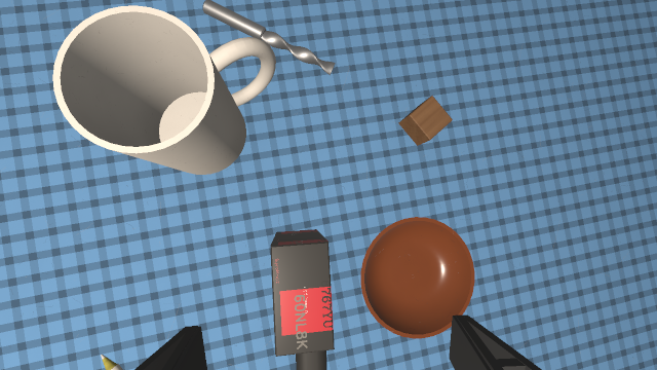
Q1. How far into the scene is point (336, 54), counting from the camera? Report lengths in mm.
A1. 267 mm

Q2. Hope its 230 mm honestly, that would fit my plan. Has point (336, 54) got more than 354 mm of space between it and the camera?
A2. Nope

